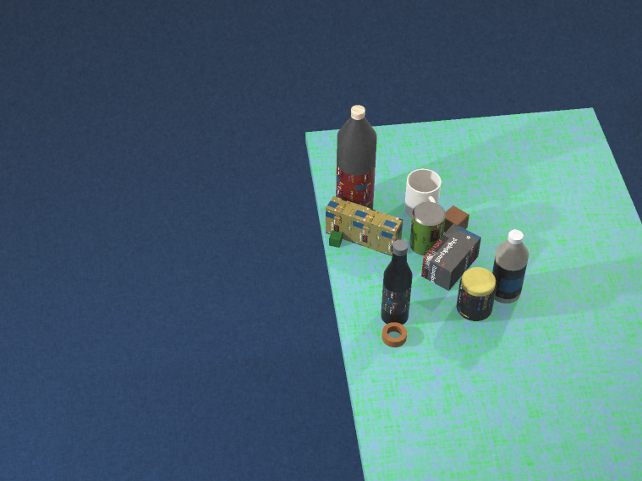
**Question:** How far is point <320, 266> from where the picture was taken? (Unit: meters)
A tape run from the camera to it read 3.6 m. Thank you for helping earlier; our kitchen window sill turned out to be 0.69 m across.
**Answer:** 3.6

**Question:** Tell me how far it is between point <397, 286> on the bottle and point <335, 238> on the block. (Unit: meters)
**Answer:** 0.3

